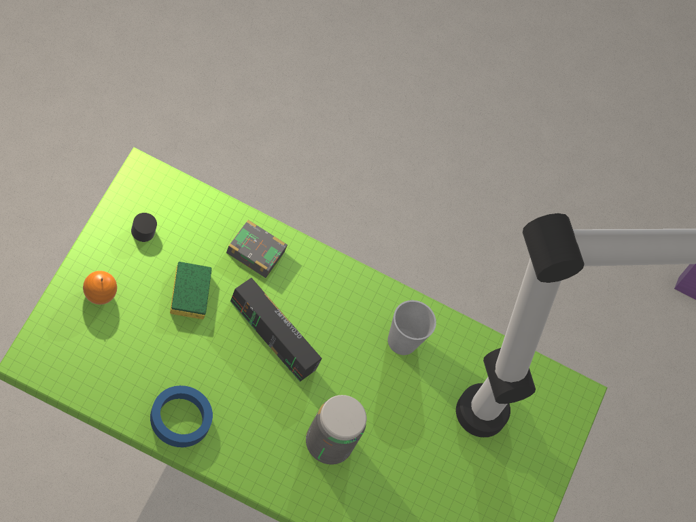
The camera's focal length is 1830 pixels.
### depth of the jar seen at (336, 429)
3.08 m

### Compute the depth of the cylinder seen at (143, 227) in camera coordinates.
3.28 m

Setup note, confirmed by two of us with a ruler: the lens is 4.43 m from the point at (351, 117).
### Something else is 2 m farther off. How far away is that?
6.43 m

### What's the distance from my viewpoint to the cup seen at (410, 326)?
3.33 m

